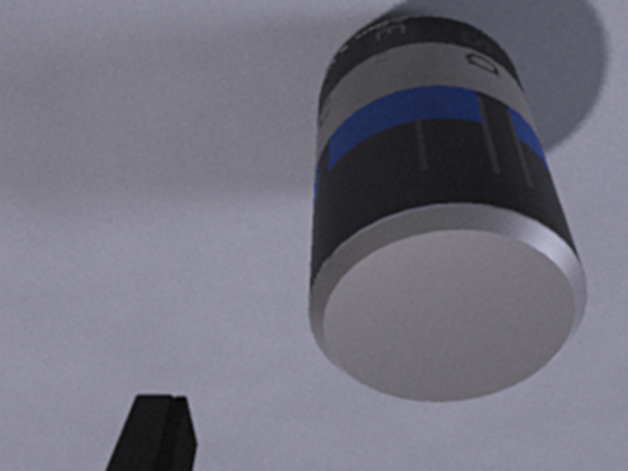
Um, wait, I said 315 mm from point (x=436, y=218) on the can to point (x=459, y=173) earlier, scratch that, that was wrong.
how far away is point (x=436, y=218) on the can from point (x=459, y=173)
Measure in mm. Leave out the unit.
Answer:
17
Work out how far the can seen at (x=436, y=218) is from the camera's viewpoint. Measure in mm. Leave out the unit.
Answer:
182
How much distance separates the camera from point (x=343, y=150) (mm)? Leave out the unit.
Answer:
222
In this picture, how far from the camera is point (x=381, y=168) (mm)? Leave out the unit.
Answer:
201
